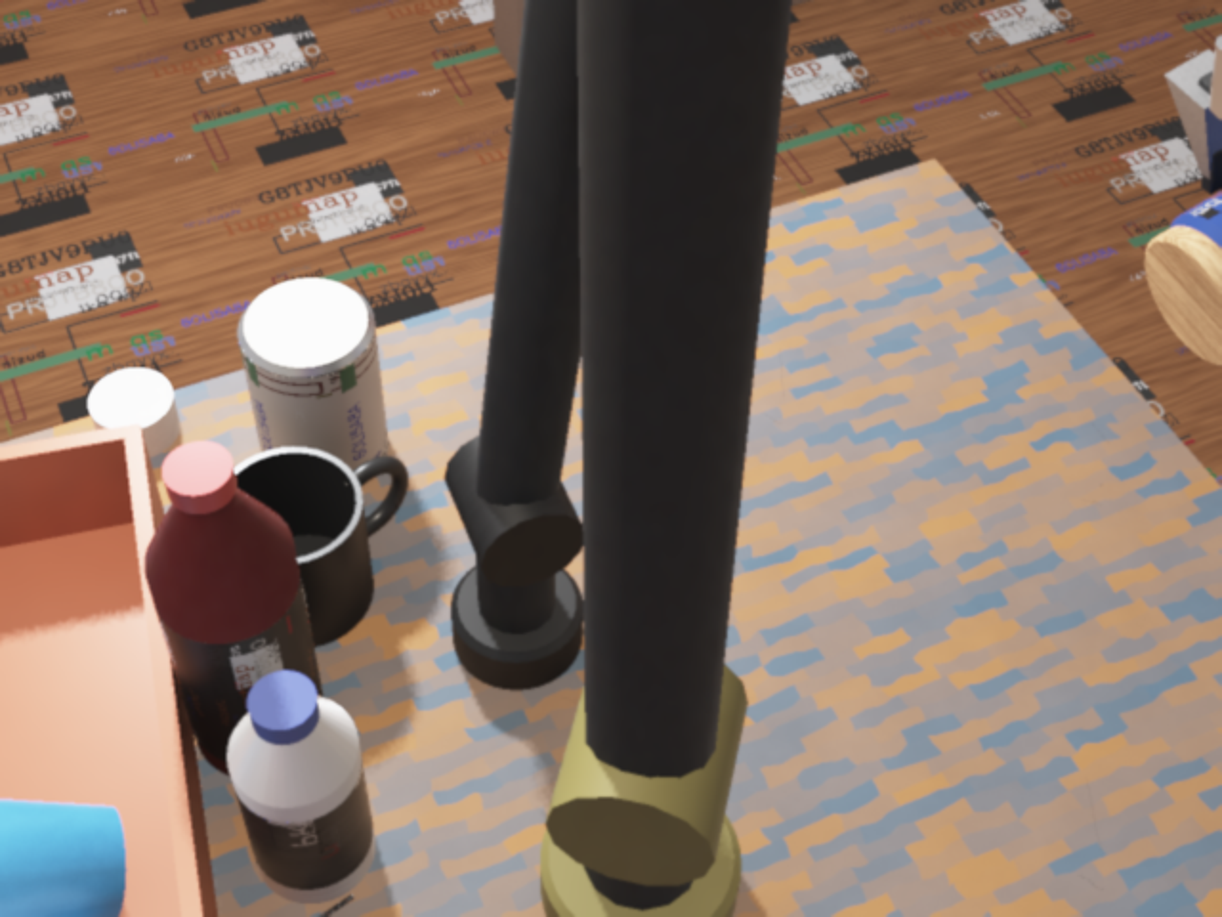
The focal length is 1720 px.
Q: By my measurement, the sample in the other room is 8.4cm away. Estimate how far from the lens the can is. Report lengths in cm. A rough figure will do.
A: 91cm.
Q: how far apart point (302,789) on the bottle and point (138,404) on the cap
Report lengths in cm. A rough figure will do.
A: 33cm.
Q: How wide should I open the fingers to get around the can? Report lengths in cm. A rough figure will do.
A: 7cm.
